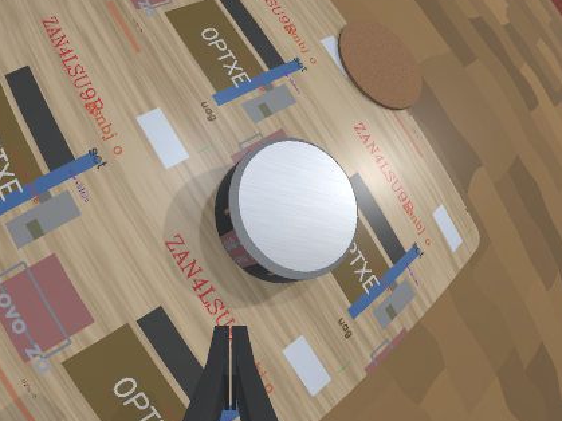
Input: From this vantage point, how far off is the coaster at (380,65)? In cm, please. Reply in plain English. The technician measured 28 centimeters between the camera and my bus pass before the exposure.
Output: About 34.8 cm from the camera.
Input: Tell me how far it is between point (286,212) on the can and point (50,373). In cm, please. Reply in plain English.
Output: approx 15.8 cm
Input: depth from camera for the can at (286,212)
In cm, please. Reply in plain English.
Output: About 23.6 cm from the camera.
